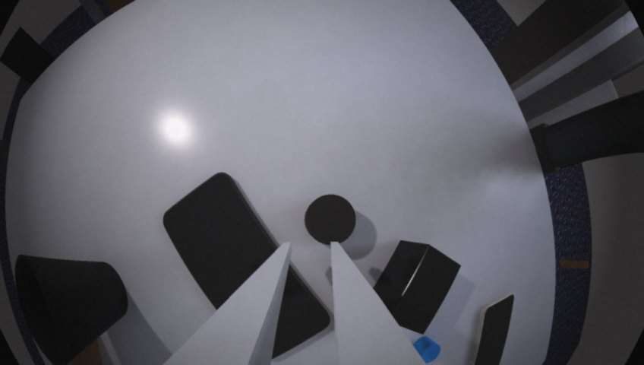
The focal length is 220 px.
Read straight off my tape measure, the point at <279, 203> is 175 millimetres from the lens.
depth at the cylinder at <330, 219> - 157 millimetres
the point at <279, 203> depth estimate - 175 millimetres
